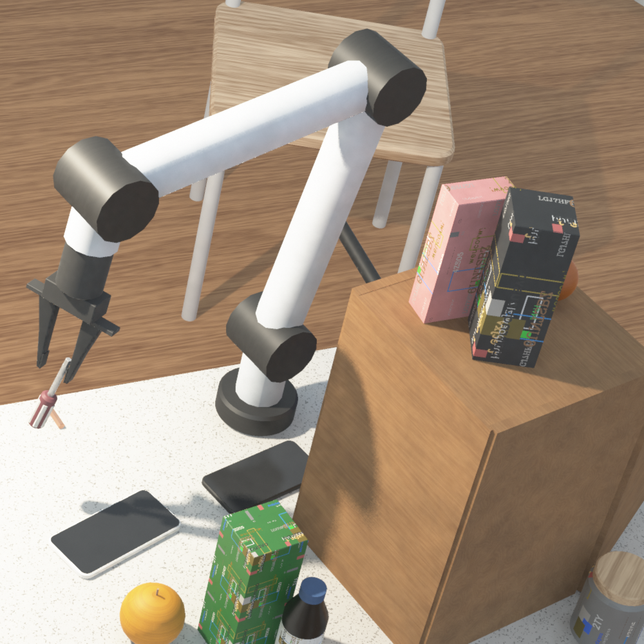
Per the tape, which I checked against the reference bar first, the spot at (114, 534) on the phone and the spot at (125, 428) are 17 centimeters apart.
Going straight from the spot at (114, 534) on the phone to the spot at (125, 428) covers 17 centimeters.
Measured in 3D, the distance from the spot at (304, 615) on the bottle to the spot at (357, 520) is 16 centimeters.
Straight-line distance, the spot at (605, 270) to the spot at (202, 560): 161 centimeters.
